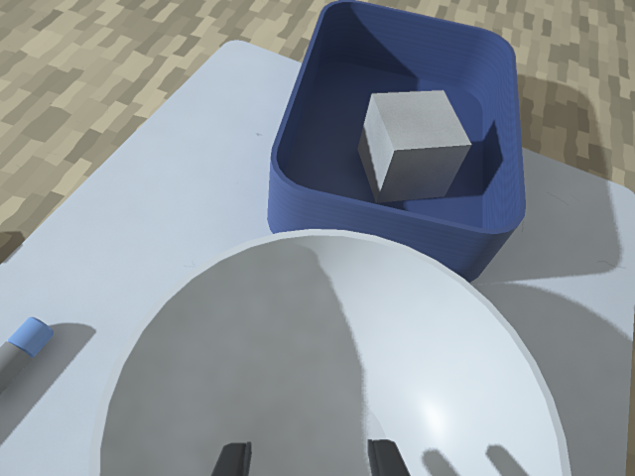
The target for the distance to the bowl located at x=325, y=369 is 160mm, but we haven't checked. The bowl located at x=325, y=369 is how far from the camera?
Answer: 216mm
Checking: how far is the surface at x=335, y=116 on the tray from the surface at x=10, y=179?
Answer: 190mm
